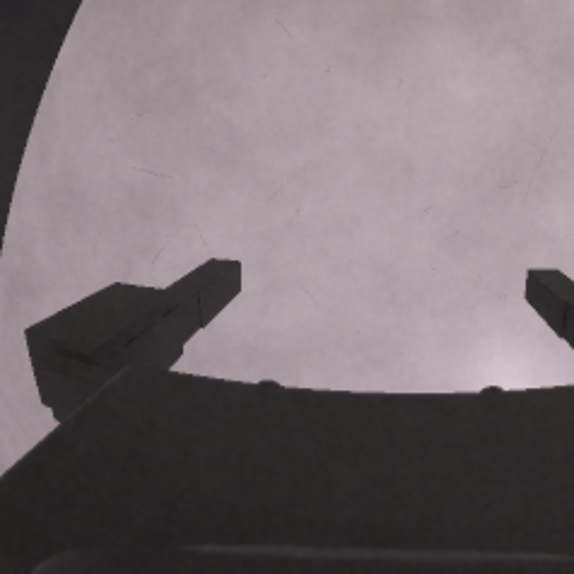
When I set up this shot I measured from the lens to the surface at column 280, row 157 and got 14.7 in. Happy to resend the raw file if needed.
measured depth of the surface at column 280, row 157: 14.7 in
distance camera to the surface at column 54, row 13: 50 in
